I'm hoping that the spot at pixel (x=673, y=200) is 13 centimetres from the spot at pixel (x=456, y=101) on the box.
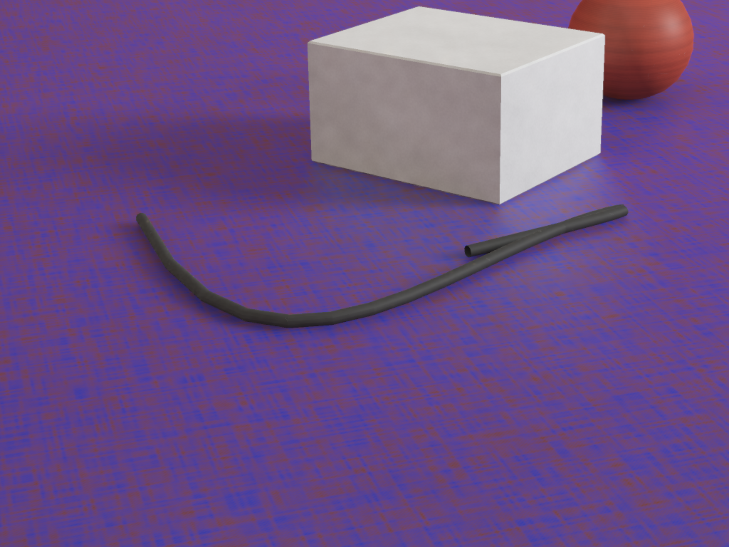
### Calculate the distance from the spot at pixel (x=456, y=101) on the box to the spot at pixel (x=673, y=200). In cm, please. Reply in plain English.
Roughly 9.7 centimetres.

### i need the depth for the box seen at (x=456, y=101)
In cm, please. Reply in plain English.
Around 61.5 centimetres.

